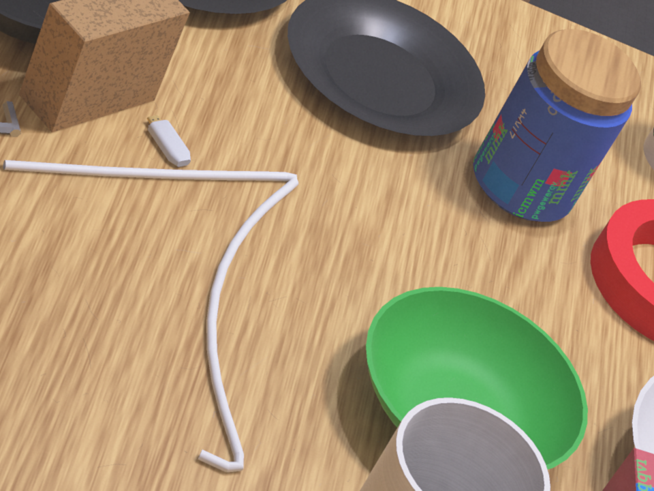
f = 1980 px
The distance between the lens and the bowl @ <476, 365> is 115 cm.
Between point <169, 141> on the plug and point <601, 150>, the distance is 27 cm.
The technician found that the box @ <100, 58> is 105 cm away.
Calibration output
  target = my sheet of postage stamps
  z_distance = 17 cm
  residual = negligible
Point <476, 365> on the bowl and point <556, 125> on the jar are 15 cm apart.
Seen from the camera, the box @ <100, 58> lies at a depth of 105 cm.
